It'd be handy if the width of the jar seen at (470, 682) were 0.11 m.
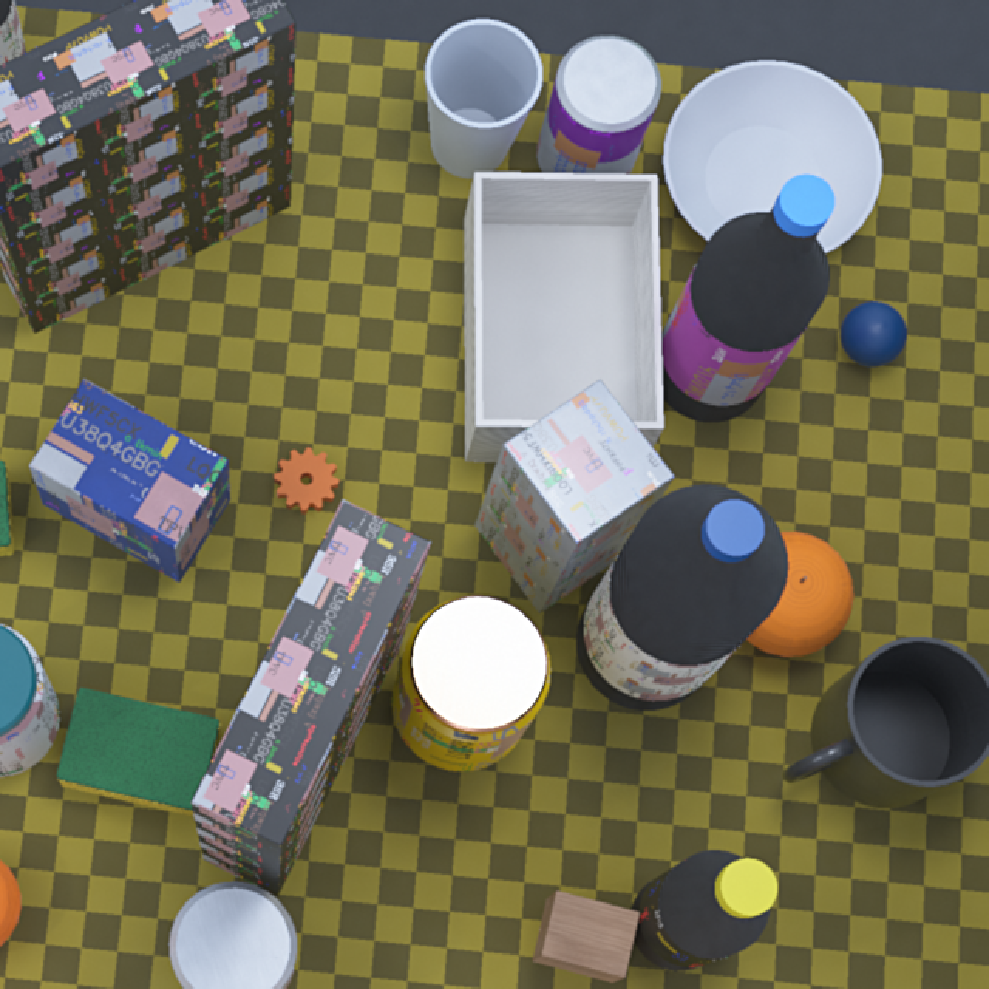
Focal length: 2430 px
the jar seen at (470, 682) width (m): 0.08
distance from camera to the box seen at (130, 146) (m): 1.41
